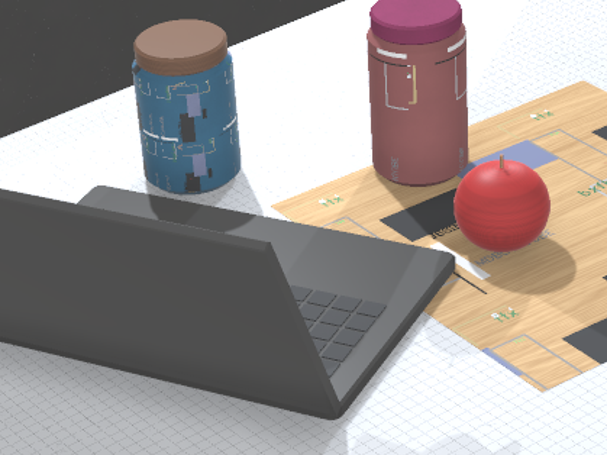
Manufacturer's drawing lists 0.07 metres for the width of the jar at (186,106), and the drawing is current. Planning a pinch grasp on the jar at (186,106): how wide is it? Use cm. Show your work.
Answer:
True size ≈ 7.0 cm (from the question)
There's nothing to calculate: the width is 7.0 cm.
